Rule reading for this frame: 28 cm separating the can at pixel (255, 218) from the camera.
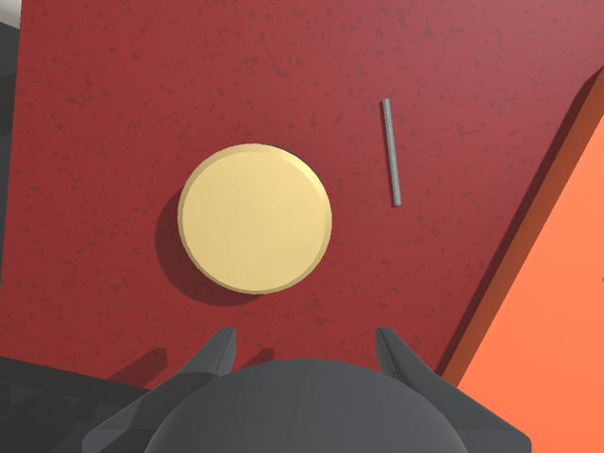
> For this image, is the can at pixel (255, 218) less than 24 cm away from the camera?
nope
